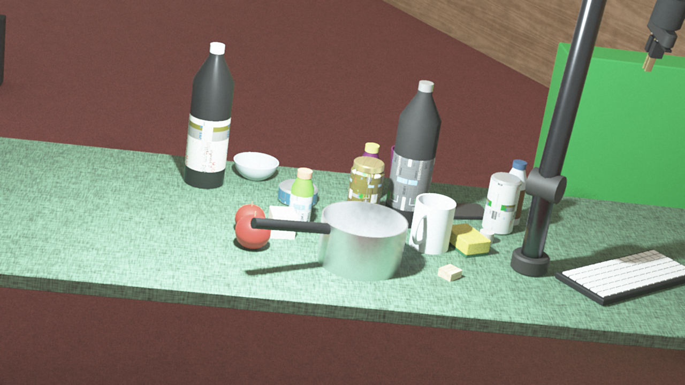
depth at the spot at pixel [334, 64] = 5.99m
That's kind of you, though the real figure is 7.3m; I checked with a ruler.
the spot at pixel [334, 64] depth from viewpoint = 7.3m
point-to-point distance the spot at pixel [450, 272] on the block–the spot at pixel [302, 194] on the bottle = 0.42m
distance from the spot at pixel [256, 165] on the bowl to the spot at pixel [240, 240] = 0.52m
